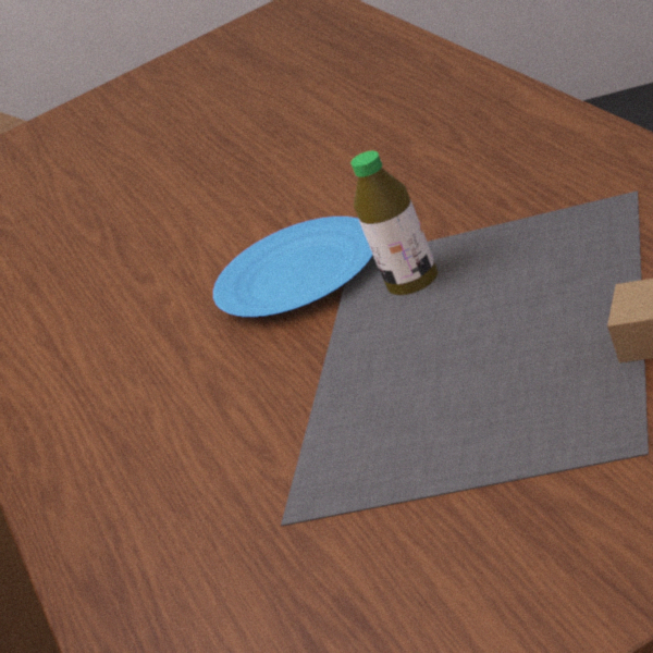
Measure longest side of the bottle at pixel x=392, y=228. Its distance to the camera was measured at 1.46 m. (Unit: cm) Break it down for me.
Depth ≈ 146.0 cm (given)
Opposite edges: (363, 154), (416, 291)
Size in pixels = √((416 − 363)² + (291 − 154)²) = 147 px
Focal length ≈ 1490 px
Actual size = depth × size in pixels / focal length = 146.0 × 147 / 1490 = 14.4 cm
